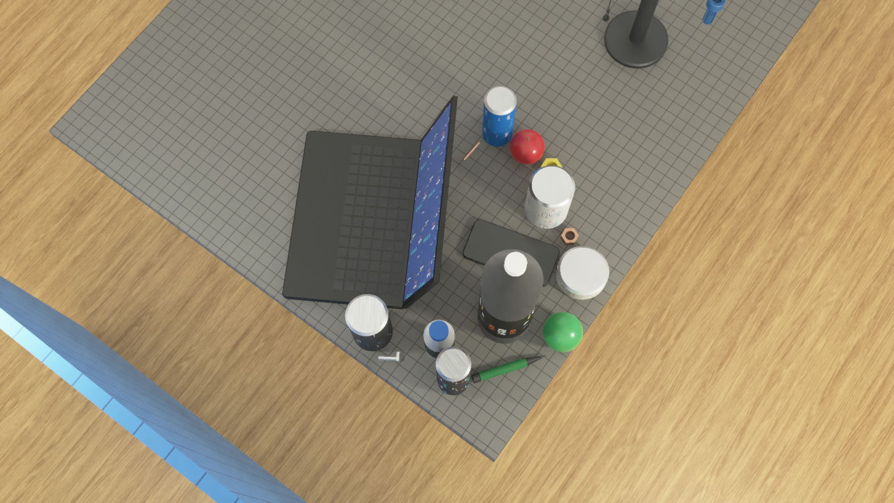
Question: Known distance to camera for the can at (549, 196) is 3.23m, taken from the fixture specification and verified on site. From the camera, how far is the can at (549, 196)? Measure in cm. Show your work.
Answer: Depth ~ 323.0 cm (from the question)
No estimate is needed, so the answer is 323.0 cm.
